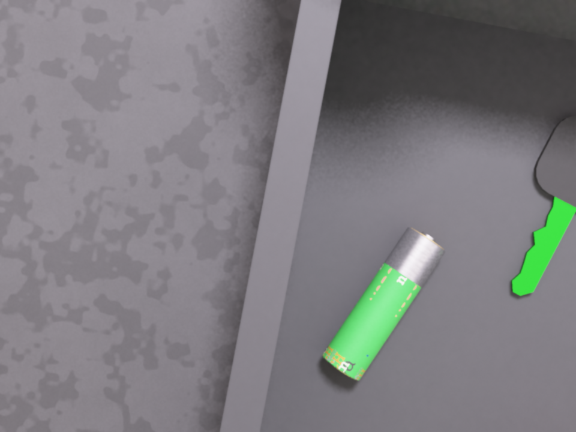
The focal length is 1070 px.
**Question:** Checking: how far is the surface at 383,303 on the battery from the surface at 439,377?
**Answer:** 4 cm

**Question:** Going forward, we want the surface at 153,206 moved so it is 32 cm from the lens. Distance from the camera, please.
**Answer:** 35 cm

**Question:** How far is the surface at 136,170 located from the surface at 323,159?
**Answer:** 6 cm

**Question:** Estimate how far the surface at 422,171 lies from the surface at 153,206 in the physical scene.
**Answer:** 9 cm

